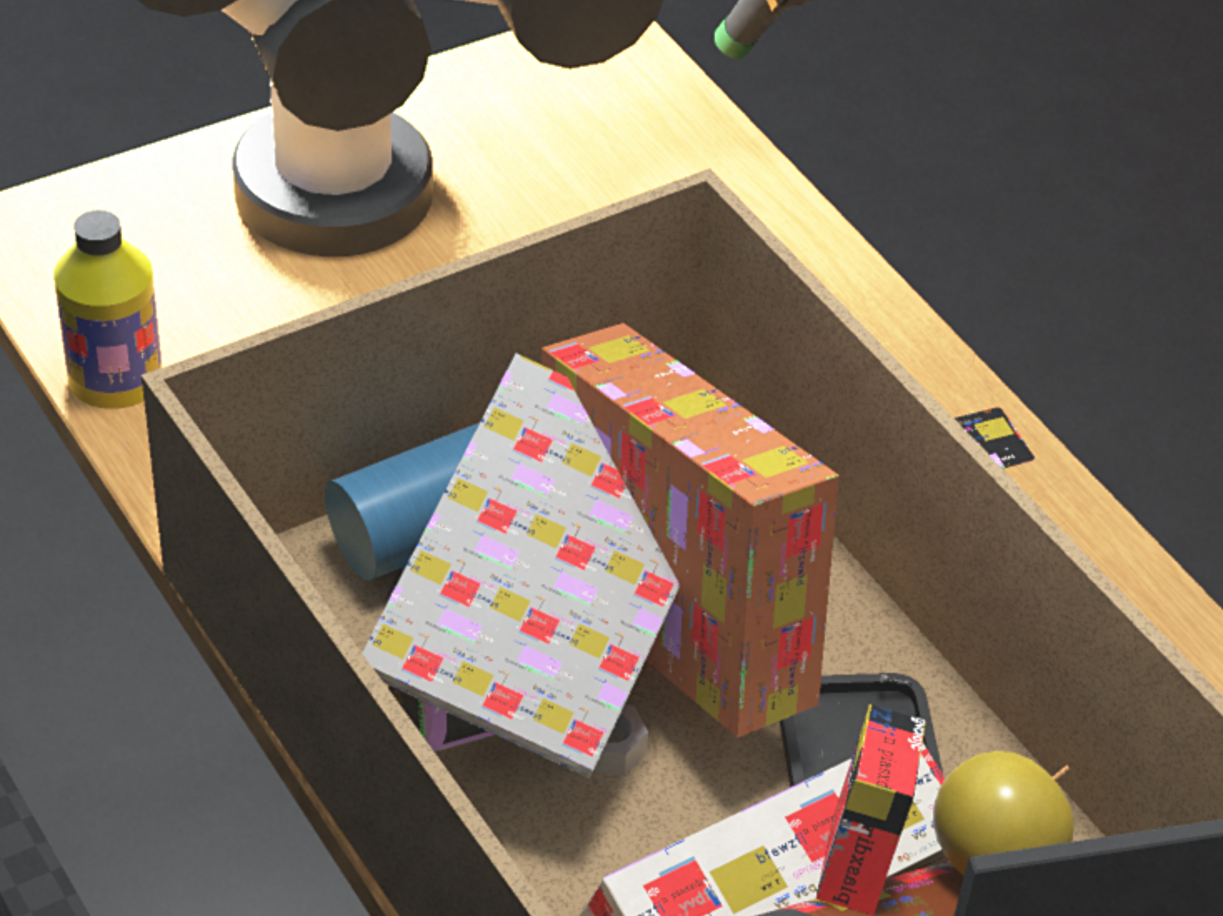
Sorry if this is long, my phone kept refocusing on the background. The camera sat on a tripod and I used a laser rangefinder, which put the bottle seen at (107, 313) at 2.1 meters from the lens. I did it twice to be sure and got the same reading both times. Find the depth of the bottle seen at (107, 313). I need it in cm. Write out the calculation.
Distance from the camera ~ 210.0 cm, as given
So the depth is 210.0 cm.
